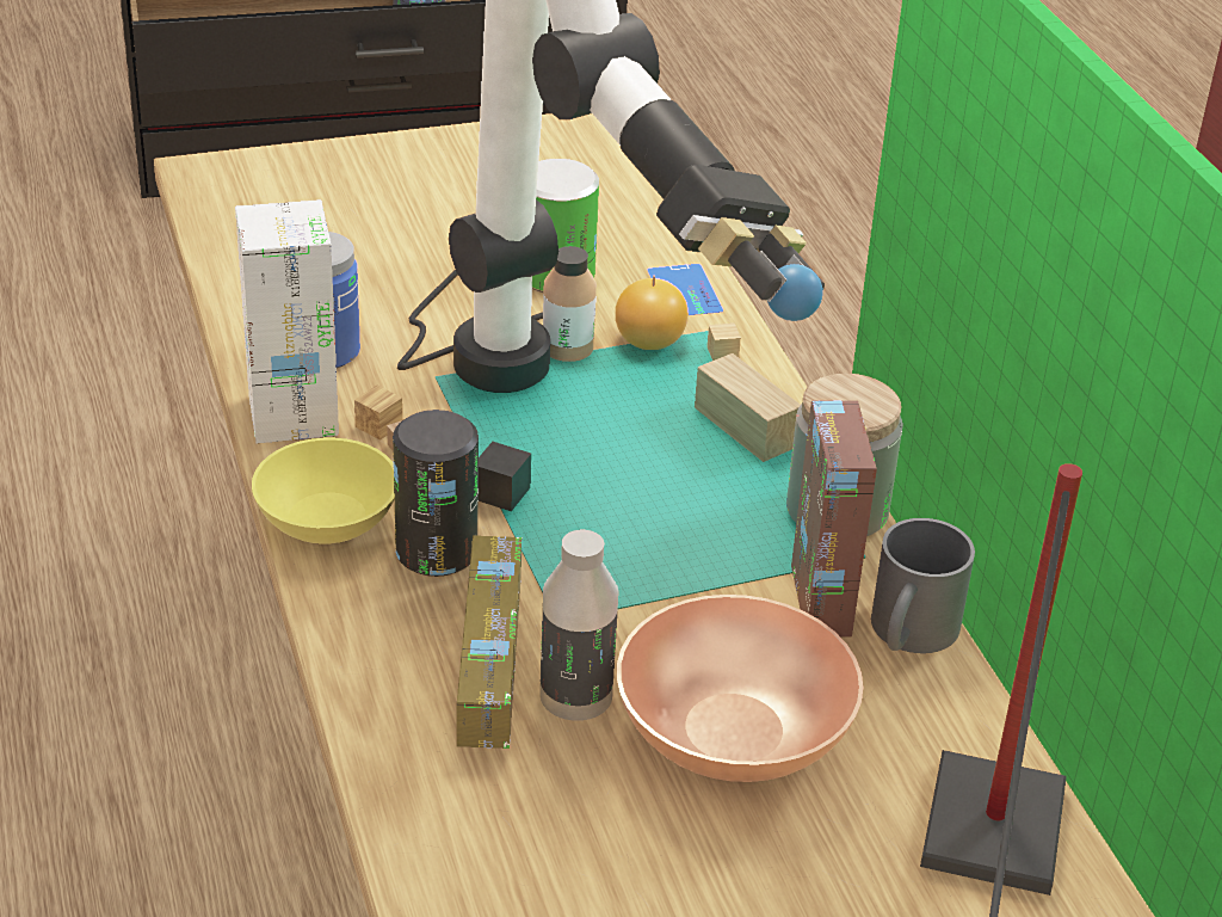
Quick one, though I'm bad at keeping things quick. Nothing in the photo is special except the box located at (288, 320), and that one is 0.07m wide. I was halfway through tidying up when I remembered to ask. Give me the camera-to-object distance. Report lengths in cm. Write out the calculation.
Real size = 7.0 cm (your figure)
Opposite edges: (243, 324), (333, 318)
Size in the image = √((333 − 243)² + (324 − 318)²) = 90 px
Focal length ≈ 2150 px
Depth = focal length × real size / size in the image = 2150 × 7.0 / 90 = 167.2 cm
